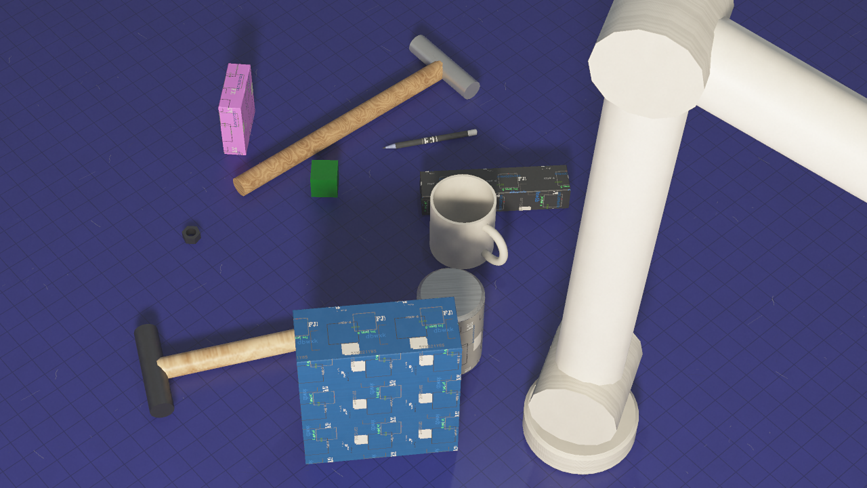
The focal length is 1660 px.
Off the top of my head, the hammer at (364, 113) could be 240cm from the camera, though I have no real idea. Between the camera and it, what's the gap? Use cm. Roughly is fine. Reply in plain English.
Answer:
The depth is 208cm.
